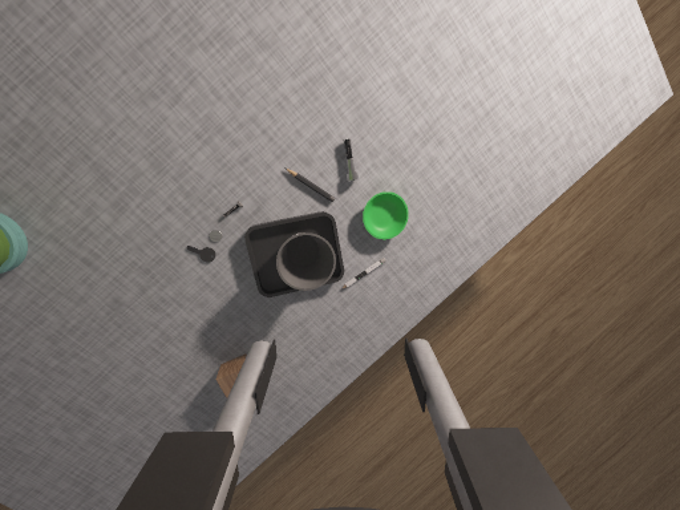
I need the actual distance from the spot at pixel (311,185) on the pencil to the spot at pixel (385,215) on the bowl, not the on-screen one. Looks like 5.3in.
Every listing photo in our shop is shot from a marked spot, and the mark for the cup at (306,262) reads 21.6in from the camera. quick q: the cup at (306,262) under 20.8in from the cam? No
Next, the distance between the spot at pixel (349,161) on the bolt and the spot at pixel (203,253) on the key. It comes to 11.4in.
